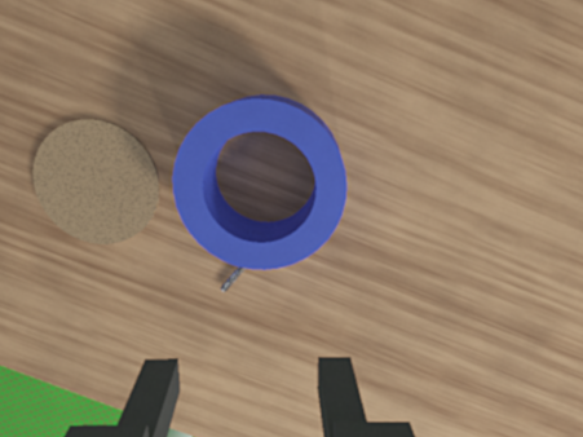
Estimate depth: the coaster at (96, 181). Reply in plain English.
That's 38.1 cm.
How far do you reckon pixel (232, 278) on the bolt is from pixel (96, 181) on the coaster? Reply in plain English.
Approximately 12.8 cm.
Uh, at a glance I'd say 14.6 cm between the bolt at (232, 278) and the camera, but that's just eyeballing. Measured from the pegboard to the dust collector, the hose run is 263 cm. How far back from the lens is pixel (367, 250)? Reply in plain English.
Approximately 39.1 cm.
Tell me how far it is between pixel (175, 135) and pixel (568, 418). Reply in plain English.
Looks like 40.1 cm.
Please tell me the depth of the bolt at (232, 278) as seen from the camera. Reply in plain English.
Its depth is about 39.6 cm.
